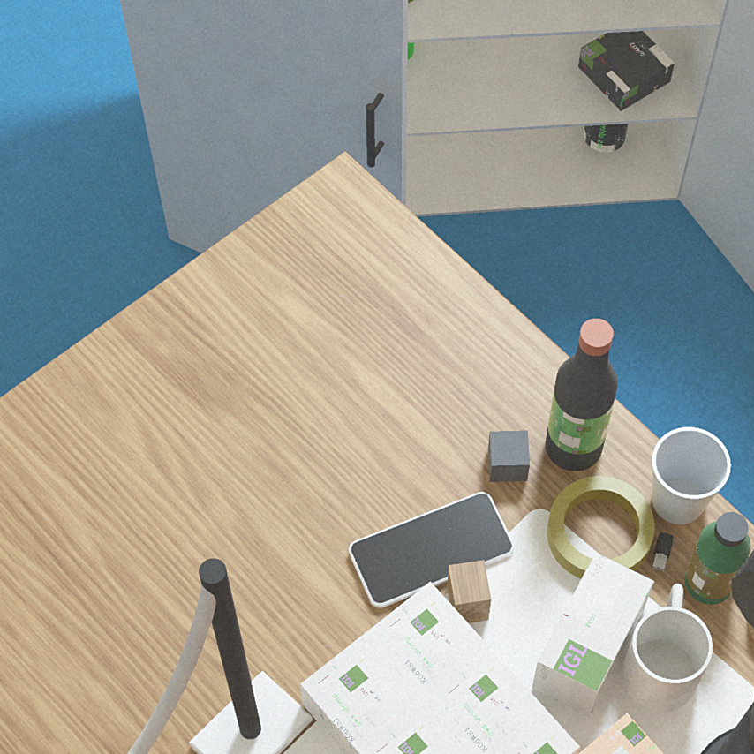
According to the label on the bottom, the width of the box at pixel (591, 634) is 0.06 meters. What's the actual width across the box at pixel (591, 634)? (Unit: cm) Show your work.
Actual size = 6.0 cm (from the question)
So the width is 6.0 cm.
